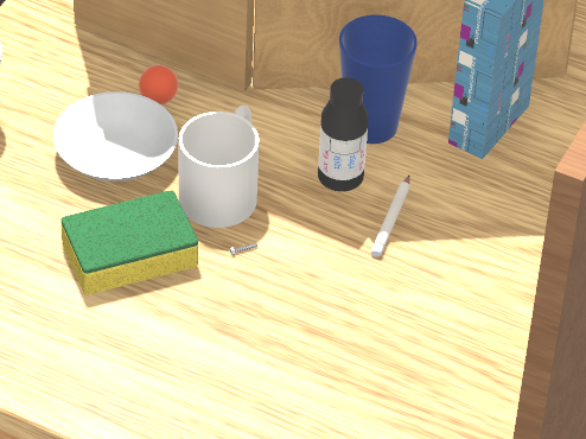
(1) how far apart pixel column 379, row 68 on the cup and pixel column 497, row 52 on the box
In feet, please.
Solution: 0.4
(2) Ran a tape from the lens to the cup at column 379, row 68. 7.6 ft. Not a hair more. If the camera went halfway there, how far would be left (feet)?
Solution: 3.8
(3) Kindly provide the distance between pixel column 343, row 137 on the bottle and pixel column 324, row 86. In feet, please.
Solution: 0.5
